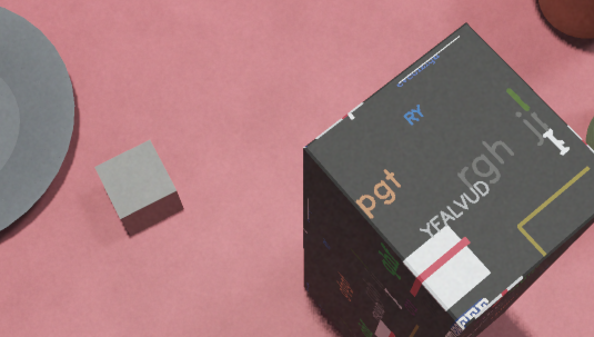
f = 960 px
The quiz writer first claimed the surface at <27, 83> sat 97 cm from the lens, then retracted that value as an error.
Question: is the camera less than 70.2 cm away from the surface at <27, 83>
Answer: yes

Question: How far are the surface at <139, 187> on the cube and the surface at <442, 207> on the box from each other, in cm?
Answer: roughly 21.4 cm

